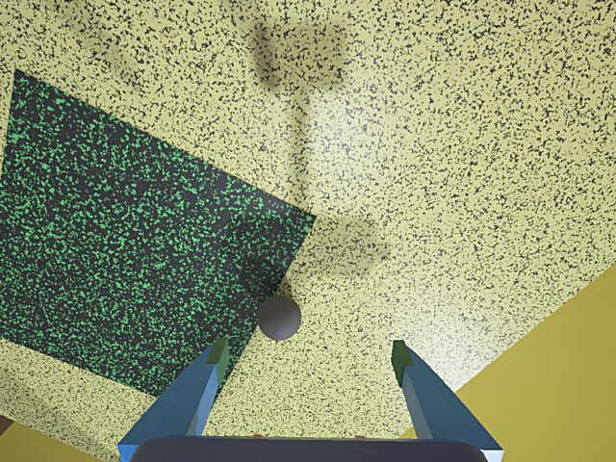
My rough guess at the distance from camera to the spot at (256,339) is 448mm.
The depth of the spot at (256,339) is 321mm.
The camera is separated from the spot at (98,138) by 252mm.
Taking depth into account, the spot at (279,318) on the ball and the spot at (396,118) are 184mm apart.
